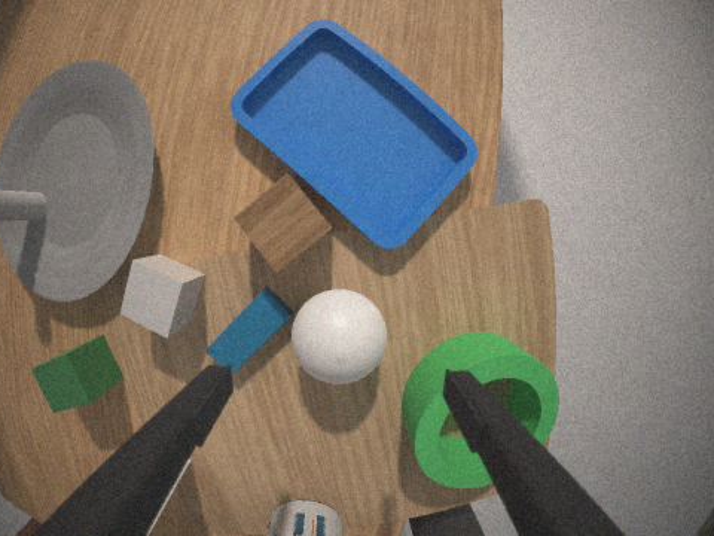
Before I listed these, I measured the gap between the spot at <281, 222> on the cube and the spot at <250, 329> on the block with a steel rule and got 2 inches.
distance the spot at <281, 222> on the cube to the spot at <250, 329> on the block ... 2 inches.
